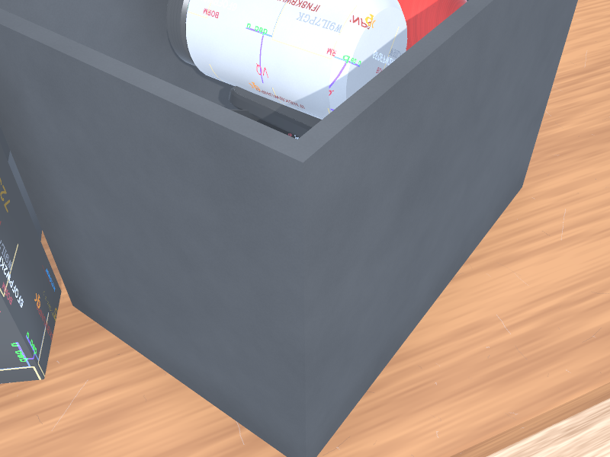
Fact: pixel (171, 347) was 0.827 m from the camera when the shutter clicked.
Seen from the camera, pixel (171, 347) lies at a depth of 0.827 m.
